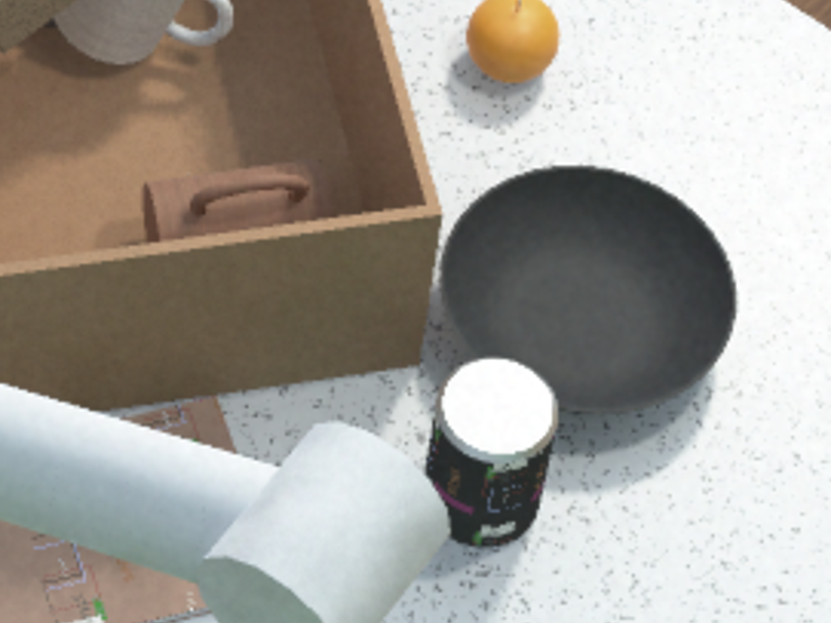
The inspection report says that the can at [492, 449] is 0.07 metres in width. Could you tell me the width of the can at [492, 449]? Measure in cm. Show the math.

Physical size: about 7.0 cm, as given
No estimate is needed, so the answer is 7.0 cm.
